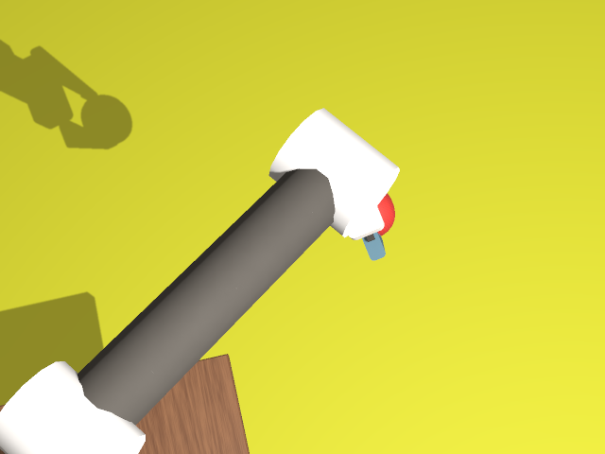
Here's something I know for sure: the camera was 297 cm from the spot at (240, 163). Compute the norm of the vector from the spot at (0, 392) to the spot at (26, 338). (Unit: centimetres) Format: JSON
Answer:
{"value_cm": 16}
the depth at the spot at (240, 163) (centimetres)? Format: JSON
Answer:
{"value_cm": 297}
